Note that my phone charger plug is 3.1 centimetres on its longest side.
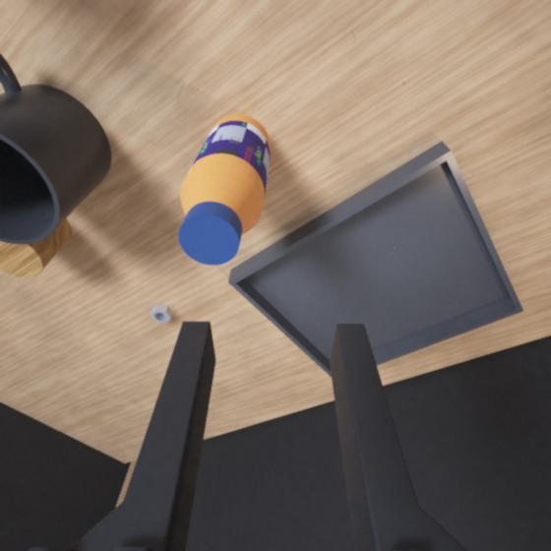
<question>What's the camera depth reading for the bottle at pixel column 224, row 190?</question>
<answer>Depth: 18.1 centimetres.</answer>
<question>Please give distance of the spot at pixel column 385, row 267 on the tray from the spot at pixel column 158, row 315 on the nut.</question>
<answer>Looks like 24.6 centimetres.</answer>
